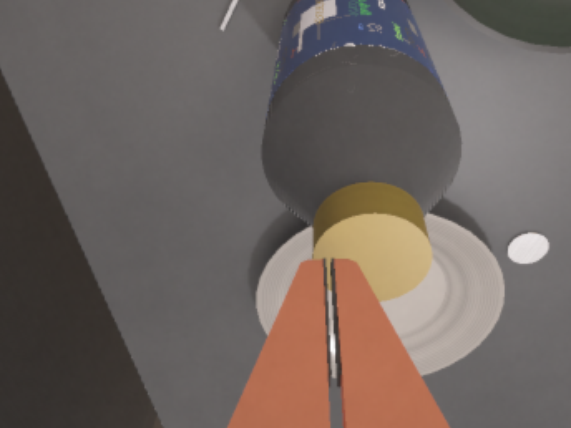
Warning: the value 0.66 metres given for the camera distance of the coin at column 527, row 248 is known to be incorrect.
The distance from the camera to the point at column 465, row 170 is 0.31 metres.
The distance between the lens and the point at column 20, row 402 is 0.85 metres.
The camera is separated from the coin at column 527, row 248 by 0.34 metres.
